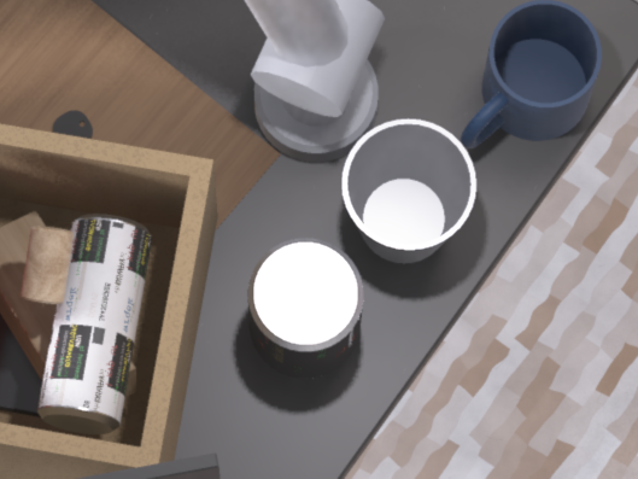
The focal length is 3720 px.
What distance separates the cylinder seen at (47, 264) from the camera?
Relative to the camera, the cylinder seen at (47, 264) sits at a depth of 7.8 feet.

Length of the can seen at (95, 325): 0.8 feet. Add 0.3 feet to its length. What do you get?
Going by the figure you gave, it's 1.1 feet.

